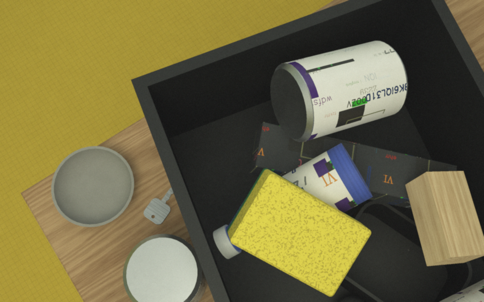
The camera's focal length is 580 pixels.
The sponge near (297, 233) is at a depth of 48 cm.
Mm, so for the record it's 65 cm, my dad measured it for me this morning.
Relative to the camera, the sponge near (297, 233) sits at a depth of 65 cm.
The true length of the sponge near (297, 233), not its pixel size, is 14 cm.
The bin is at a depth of 87 cm.
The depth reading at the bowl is 90 cm.
